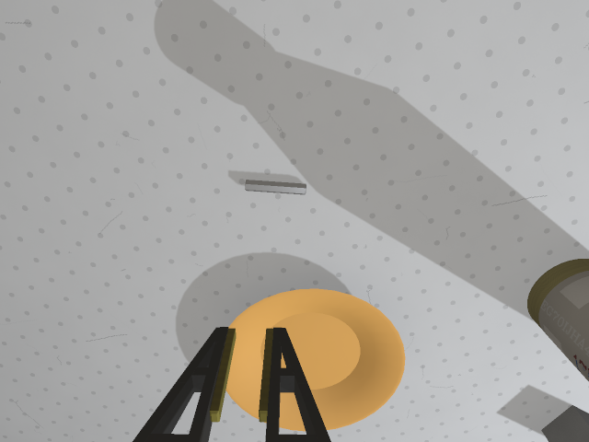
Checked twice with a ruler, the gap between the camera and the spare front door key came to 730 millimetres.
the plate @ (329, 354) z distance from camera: 298 millimetres
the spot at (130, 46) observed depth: 212 millimetres
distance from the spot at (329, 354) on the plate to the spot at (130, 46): 254 millimetres
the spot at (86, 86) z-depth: 221 millimetres
